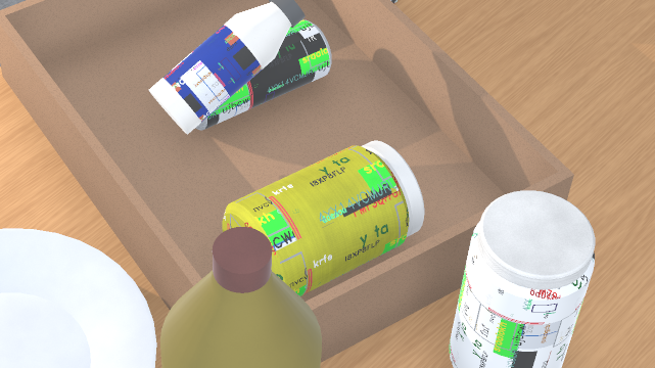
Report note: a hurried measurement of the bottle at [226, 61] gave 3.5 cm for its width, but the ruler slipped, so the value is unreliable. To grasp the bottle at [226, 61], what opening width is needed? 4.8 cm.
